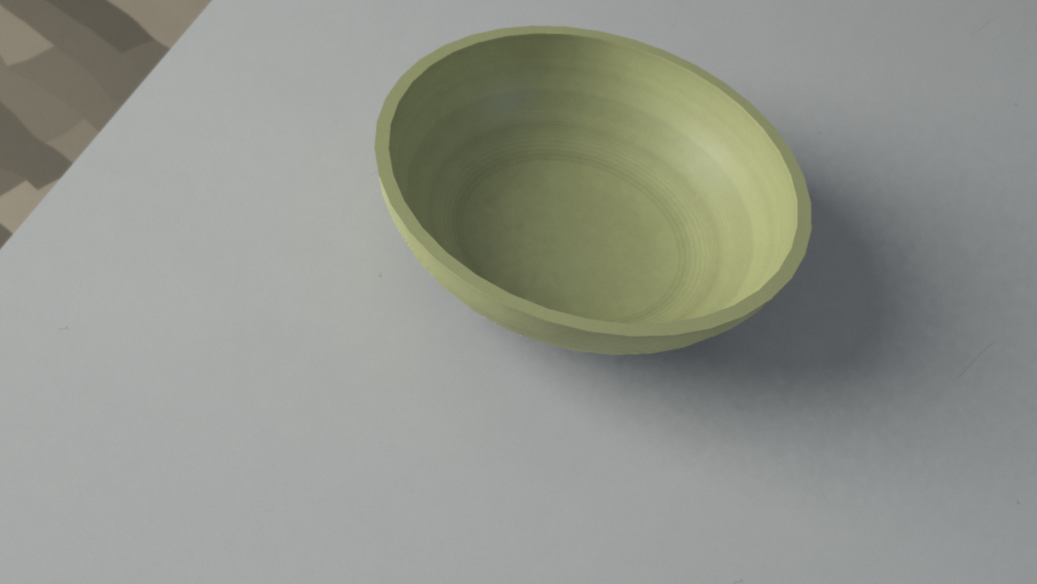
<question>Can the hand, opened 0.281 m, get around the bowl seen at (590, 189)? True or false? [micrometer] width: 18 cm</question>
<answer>True</answer>
